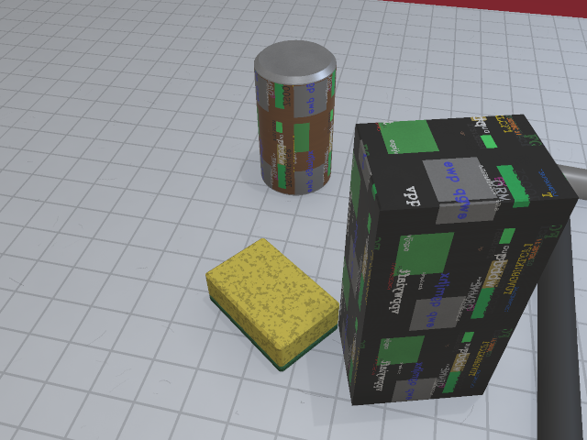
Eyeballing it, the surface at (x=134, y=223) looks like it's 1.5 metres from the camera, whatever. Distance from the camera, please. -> Estimated at 0.479 metres.
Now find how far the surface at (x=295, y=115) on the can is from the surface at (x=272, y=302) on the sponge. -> Just about 0.152 metres.
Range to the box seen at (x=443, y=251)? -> Its depth is about 0.255 metres.
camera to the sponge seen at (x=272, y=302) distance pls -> 0.379 metres, roughly.
